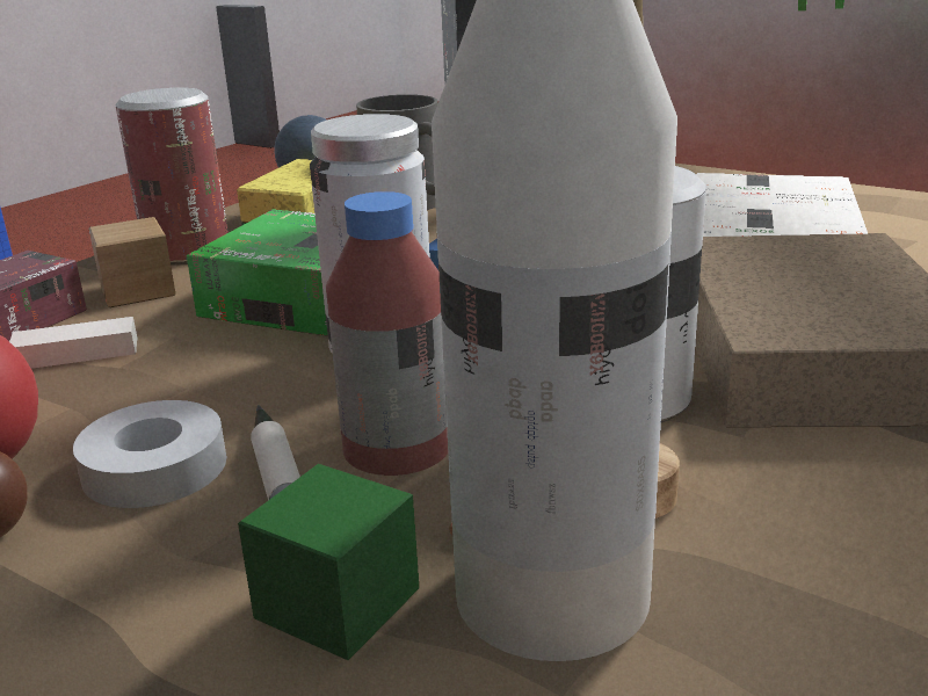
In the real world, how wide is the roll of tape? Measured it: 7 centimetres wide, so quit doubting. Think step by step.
True size = 7.0 cm (as stated)
No estimate is needed, so the answer is 7.0 cm.
